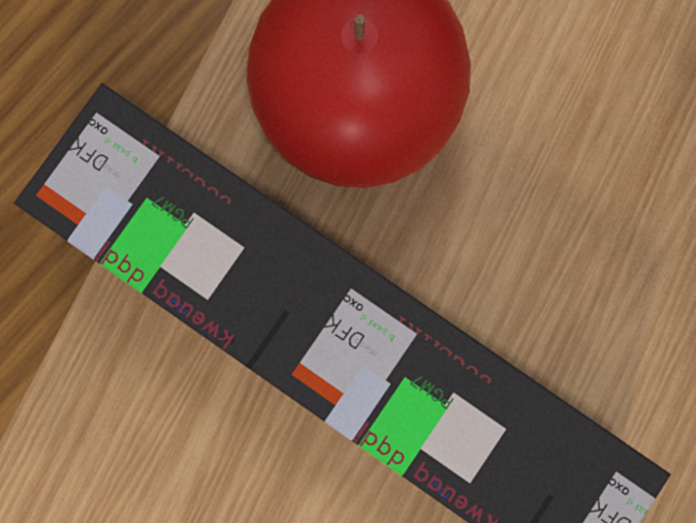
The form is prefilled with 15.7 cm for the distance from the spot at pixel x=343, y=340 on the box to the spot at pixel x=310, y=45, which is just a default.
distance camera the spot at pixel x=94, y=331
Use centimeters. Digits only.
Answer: 24.6
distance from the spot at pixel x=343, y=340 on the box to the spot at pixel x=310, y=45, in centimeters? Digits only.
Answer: 8.3
